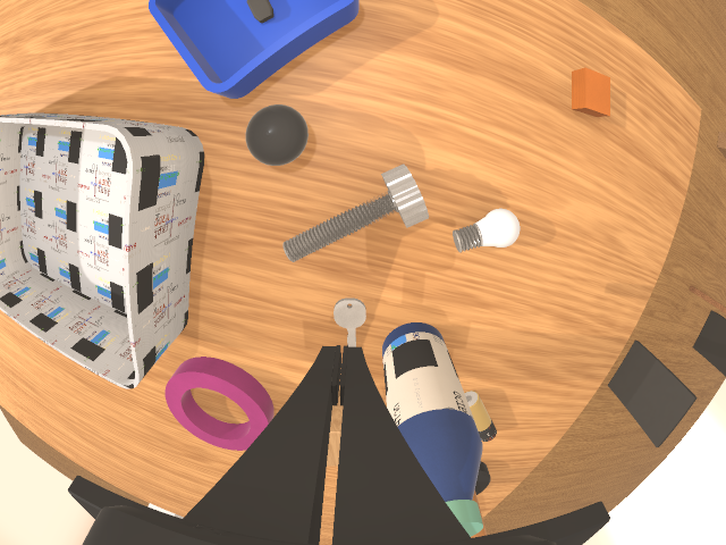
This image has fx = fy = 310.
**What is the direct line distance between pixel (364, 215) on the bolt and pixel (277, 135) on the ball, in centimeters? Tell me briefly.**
Close to 7.2 centimeters.

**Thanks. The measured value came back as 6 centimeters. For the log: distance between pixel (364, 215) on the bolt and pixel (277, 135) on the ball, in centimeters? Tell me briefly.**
6 centimeters

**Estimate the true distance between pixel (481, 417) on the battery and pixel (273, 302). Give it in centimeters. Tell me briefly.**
It comes to 18.5 centimeters.

